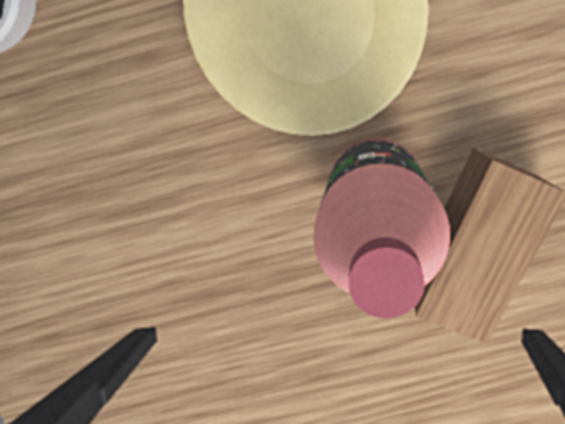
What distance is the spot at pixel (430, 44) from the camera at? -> In camera coordinates, the spot at pixel (430, 44) has a depth of 34 centimeters.
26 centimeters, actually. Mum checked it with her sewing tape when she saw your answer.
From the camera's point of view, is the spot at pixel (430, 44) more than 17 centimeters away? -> Yes.
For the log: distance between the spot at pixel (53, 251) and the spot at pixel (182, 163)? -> Straight-line distance, the spot at pixel (53, 251) to the spot at pixel (182, 163): 10 centimeters.
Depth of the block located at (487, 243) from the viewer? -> The z-distance from the camera to the block located at (487, 243) is 24 centimeters.
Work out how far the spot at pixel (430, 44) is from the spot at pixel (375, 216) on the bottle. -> The segment joining the spot at pixel (375, 216) on the bottle and the spot at pixel (430, 44) has a length of 14 centimeters.
